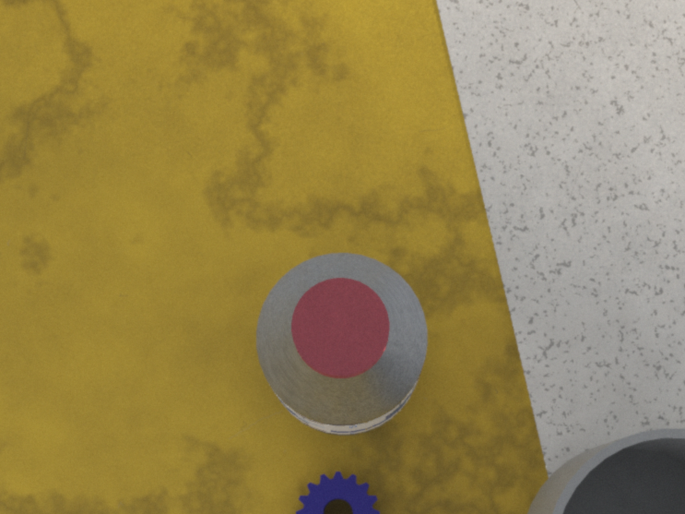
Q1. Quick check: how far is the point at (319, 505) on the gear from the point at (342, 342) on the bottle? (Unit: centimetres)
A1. 13

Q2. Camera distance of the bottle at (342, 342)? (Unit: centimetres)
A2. 67.9

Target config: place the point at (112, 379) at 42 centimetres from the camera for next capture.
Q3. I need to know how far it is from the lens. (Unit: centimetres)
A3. 81.6

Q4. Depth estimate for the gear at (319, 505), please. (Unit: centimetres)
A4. 79.2

